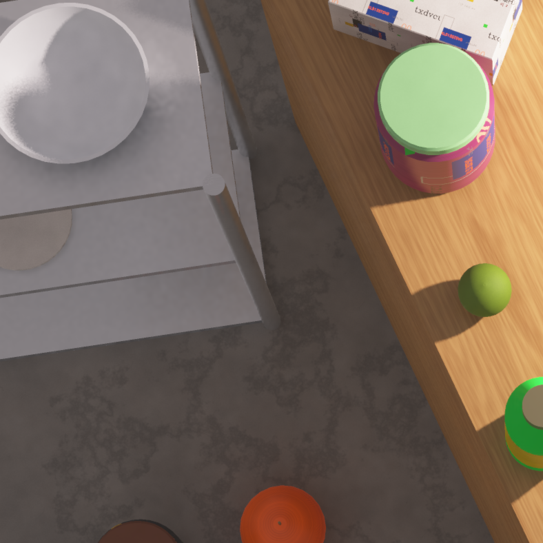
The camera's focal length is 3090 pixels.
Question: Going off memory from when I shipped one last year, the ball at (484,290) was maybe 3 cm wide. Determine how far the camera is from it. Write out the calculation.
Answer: Actual size ≈ 3.9 cm
Opposite edges: (457, 290), (510, 290)
Apparent size = 510 − 457 = 53 px
Depth = focal length × actual size / apparent size = 3090 × 3.9 / 53 = 227.4 cm
